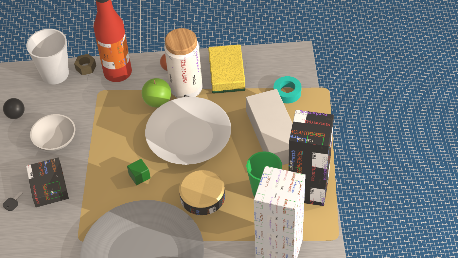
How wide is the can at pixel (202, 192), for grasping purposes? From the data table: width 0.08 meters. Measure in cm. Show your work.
Real size ≈ 8.0 cm (your figure)
So the width is 8.0 cm.
